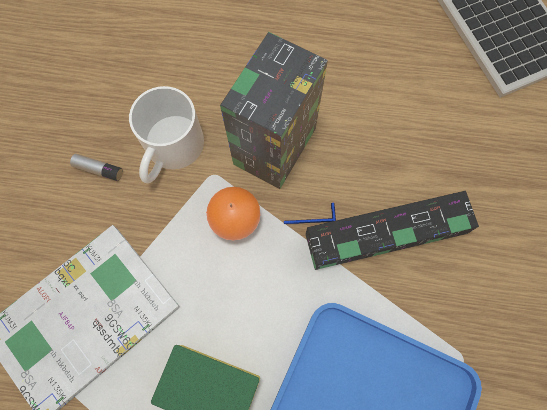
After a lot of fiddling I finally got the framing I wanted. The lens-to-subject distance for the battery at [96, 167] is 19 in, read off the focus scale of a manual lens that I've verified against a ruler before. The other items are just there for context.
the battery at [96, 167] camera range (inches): 19
